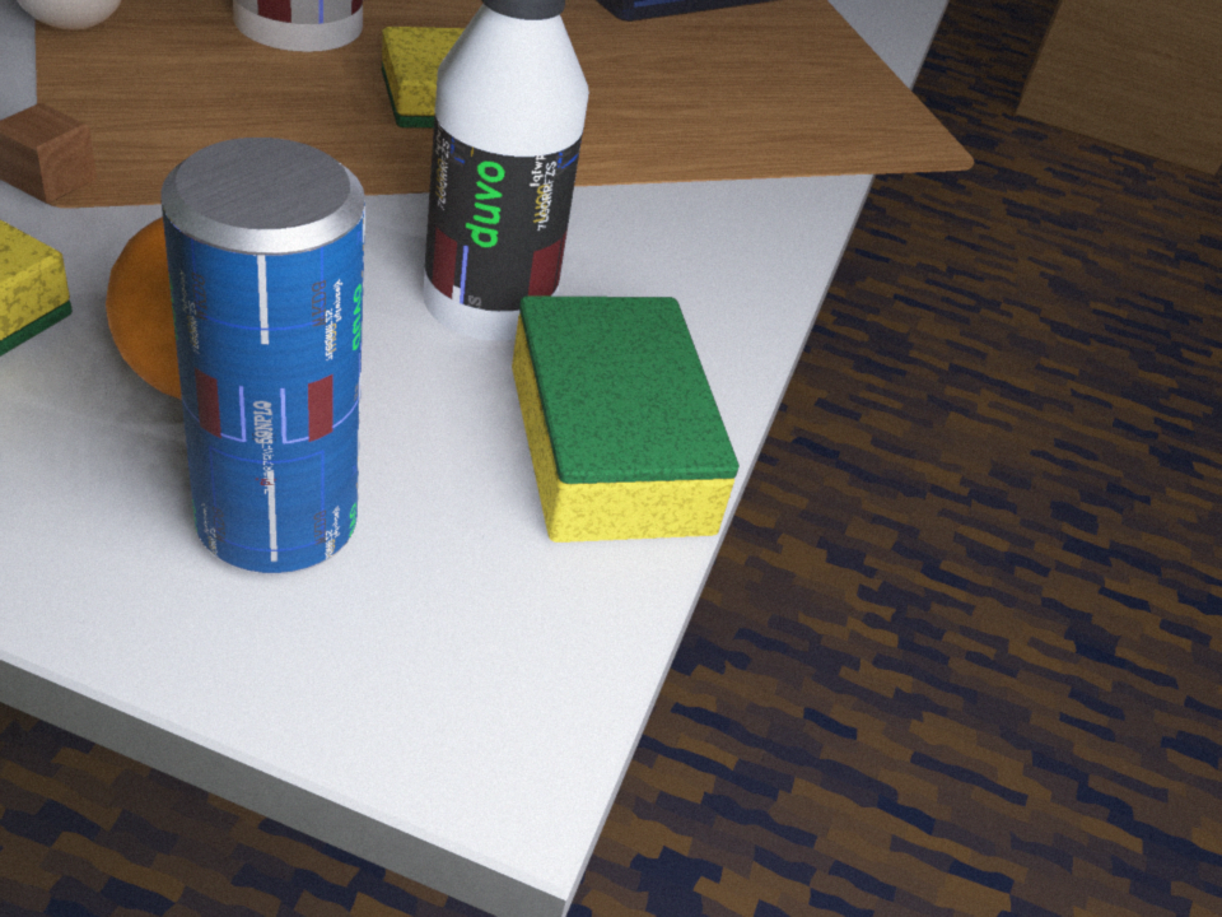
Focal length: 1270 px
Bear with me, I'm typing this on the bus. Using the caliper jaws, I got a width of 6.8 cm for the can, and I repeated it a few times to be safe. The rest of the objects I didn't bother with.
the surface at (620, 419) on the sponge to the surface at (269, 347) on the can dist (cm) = 18.4
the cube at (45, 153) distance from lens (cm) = 69.7
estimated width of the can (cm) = 6.8
